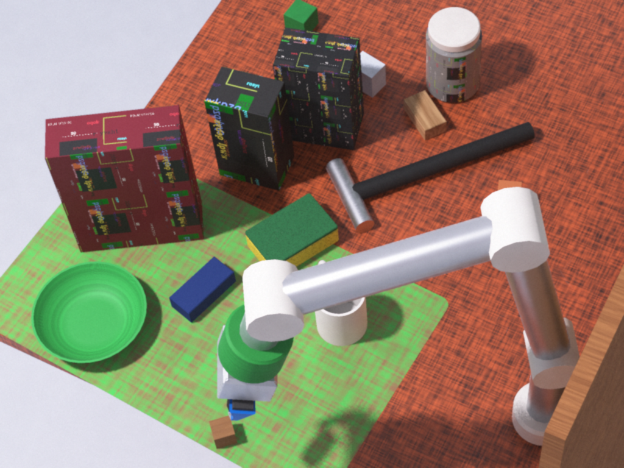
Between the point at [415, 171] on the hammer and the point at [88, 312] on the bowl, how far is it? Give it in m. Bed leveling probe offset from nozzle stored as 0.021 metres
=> approx. 0.48 metres
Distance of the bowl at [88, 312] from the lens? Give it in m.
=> approx. 1.89 metres
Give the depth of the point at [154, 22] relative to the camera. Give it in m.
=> approx. 3.28 metres
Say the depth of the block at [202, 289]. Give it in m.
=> approx. 1.87 metres
